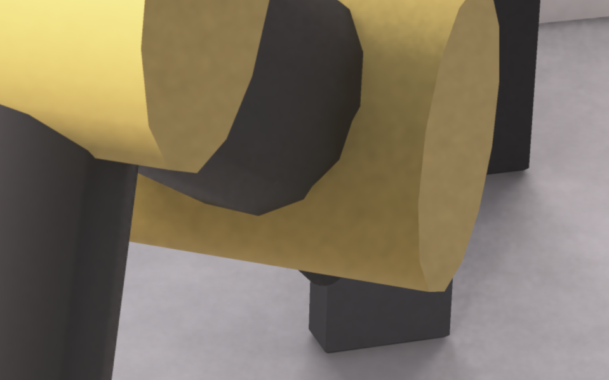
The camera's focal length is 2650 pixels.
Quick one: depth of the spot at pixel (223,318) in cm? Estimated at 264.7 cm.
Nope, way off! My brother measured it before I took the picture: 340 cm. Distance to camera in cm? The stated value is 340 cm.
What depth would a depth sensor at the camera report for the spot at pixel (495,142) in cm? 380.1 cm from the camera.
